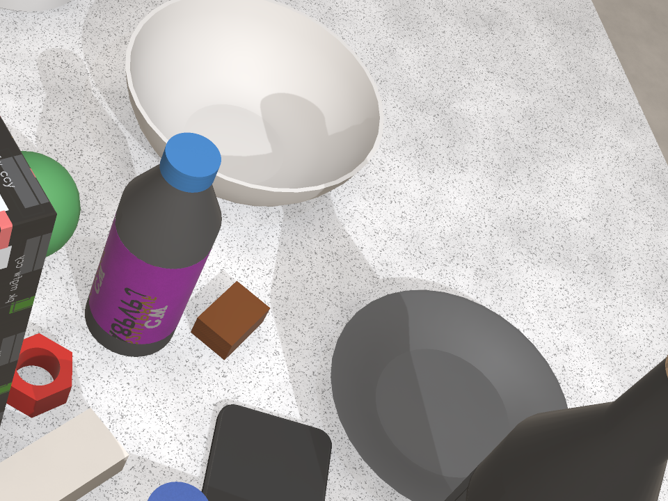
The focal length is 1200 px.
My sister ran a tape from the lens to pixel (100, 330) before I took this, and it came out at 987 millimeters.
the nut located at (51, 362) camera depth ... 955 millimeters
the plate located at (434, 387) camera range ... 1084 millimeters
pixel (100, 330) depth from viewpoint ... 987 millimeters
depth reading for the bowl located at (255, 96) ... 1219 millimeters
